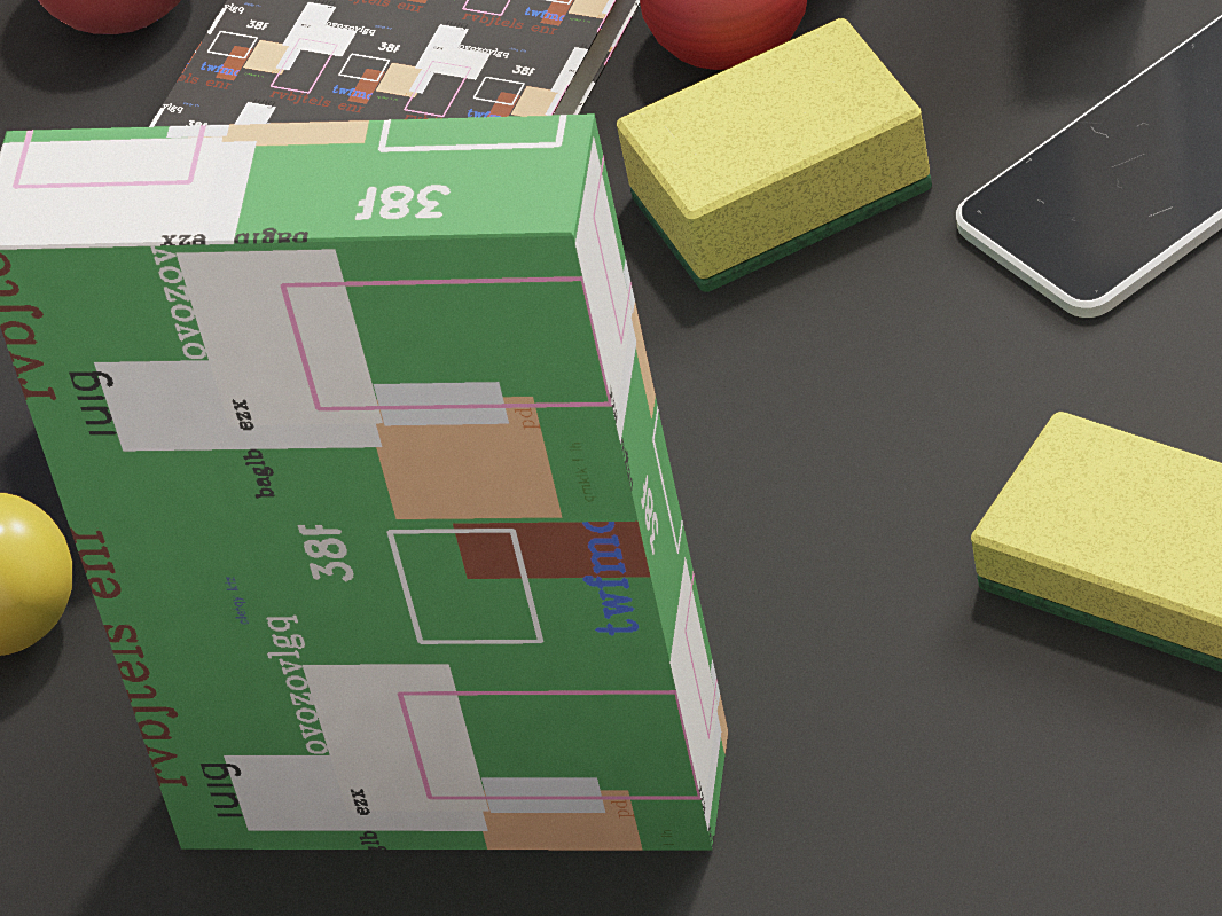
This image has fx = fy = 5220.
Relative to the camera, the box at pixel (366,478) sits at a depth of 1.6 metres.
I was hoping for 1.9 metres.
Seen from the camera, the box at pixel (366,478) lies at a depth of 1.6 metres.
